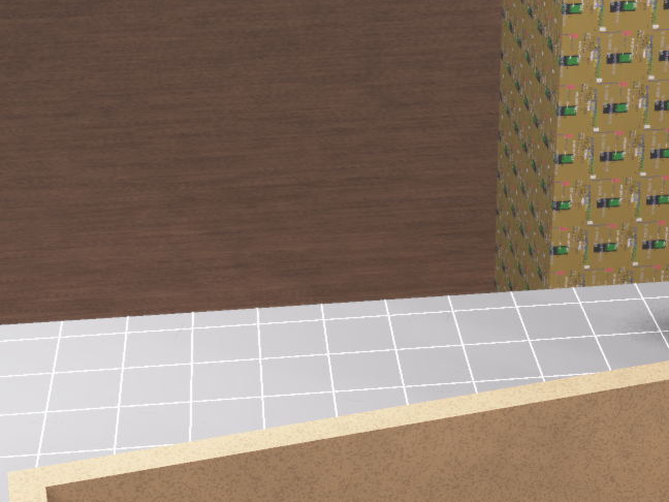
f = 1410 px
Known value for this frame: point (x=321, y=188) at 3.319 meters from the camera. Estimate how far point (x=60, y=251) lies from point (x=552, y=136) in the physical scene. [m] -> 1.283 meters
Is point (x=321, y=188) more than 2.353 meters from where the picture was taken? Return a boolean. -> true
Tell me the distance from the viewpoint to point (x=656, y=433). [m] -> 0.602 meters
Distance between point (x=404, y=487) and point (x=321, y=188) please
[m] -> 2.749 meters
